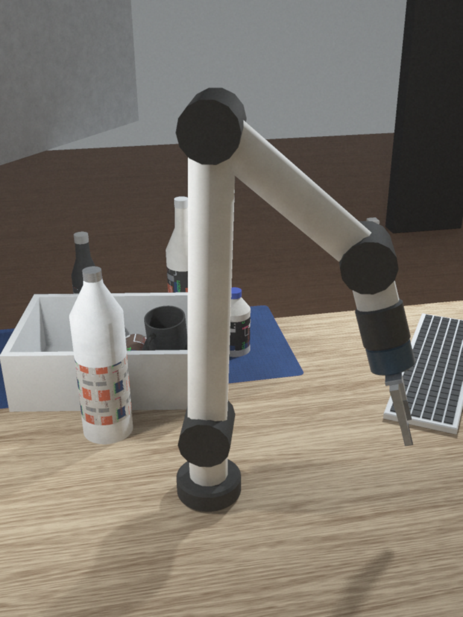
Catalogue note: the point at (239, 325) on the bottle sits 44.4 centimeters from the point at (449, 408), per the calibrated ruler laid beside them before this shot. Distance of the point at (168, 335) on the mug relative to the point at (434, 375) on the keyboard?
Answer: Roughly 52.9 centimeters.
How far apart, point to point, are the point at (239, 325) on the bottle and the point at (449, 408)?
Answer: 44.4 centimeters.
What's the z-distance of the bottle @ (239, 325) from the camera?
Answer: Roughly 146 centimeters.
